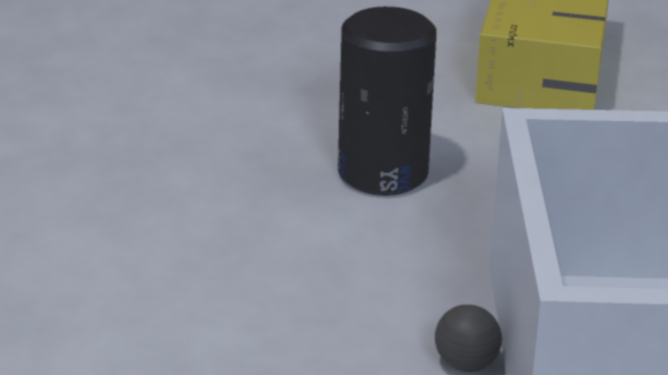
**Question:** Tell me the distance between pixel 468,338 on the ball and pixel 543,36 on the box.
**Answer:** Roughly 34.8 cm in a straight line.

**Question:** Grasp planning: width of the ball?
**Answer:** I'd put it at 3.8 cm.

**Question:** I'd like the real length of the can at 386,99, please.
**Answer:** I'd put the can at 386,99 at 13.4 cm.

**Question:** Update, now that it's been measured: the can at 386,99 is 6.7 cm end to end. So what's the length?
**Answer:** The answer is 6.7 cm.

